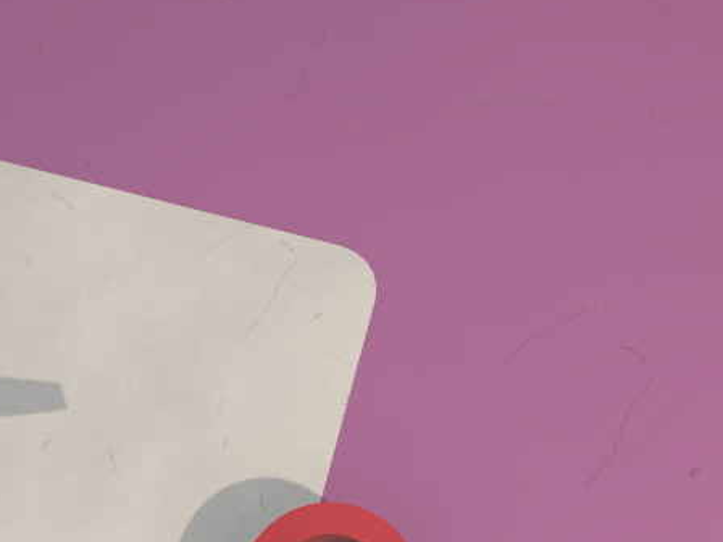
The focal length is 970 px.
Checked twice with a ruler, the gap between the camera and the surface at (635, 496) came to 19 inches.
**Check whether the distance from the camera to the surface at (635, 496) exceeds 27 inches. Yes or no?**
no

